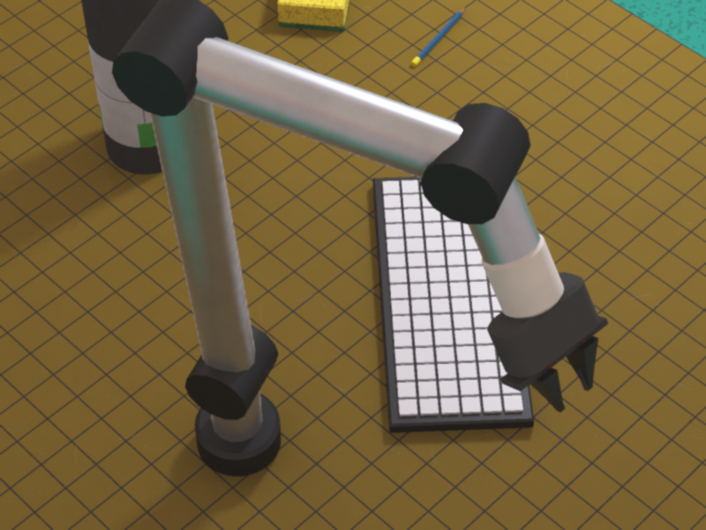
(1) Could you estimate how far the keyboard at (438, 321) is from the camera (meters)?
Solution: 1.578 m.
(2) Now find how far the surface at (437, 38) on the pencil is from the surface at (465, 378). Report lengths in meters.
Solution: 0.461 m.
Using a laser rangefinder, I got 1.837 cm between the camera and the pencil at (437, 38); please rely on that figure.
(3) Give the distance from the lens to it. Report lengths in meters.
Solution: That 1.837 cm doesn't fit this picture. I'd estimate 1.837 m.
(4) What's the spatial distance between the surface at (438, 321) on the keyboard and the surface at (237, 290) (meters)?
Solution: 0.302 m.
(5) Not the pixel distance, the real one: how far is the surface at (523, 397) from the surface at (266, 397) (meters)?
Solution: 0.233 m.
